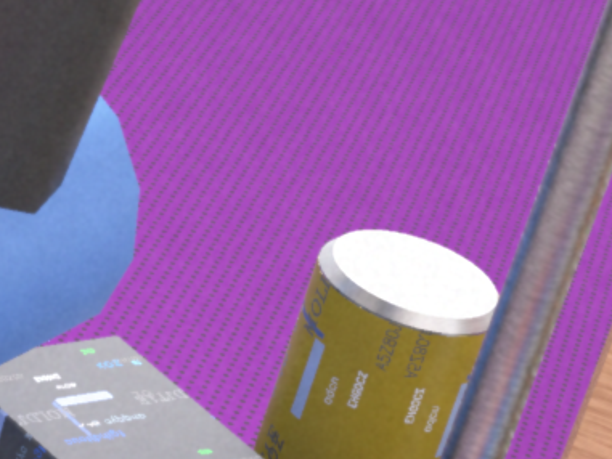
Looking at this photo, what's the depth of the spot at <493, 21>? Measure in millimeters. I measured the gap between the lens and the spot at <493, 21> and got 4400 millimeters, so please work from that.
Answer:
4400 millimeters
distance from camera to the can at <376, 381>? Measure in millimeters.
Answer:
About 1088 millimeters
